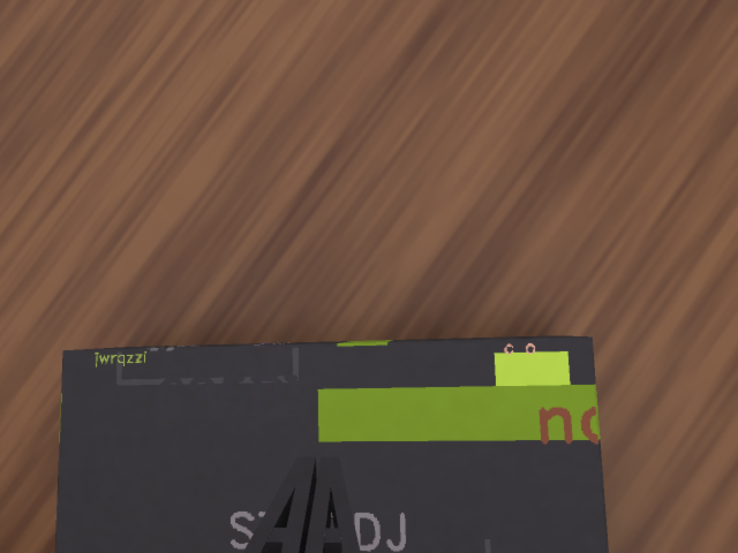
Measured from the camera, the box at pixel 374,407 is 140 mm away.
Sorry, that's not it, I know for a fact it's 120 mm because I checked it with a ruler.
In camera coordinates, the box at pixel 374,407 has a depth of 120 mm.
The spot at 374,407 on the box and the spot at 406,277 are 47 mm apart.
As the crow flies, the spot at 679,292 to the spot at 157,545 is 156 mm.
